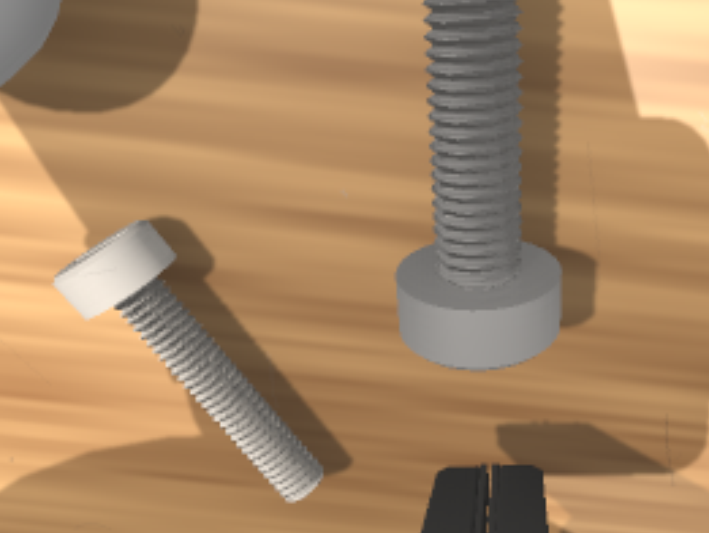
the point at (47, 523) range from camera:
161 mm
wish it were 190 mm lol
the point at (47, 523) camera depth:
161 mm
